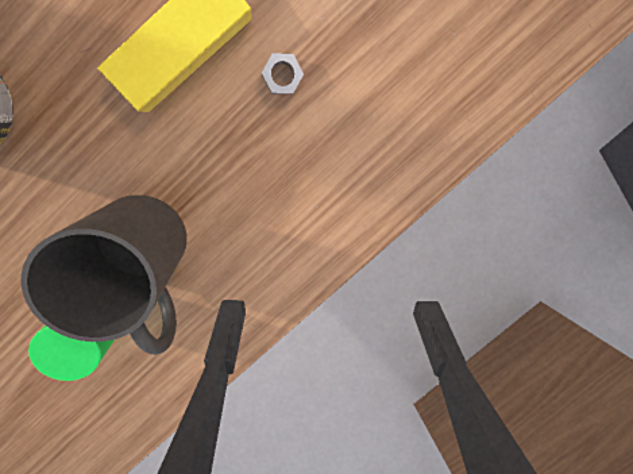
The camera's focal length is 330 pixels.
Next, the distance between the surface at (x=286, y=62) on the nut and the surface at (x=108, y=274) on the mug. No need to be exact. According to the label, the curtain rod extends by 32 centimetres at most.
21 centimetres.

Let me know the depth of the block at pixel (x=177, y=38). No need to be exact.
19 centimetres.

